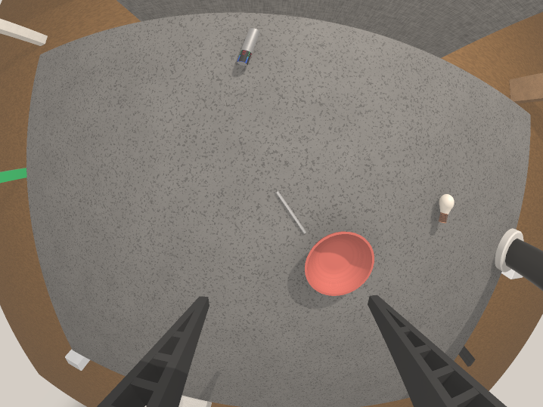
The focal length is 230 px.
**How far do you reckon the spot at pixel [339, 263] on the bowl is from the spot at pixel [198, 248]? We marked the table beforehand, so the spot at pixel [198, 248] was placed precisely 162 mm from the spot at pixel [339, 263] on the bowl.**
162 mm

